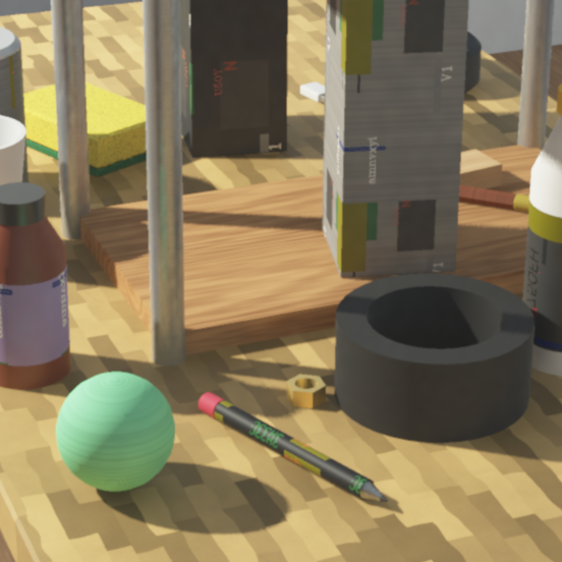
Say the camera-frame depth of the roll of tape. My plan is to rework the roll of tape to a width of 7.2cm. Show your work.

True span ≈ 10.7 cm
Edges: (335, 354), (531, 362)
Span in the image = √((531 - 335)² + (362 - 354)²) = 196 px
Focal length ≈ 1910 px
Depth = focal length · true span / span in the image = 1910 · 10.7 / 196 = 104.3 cm
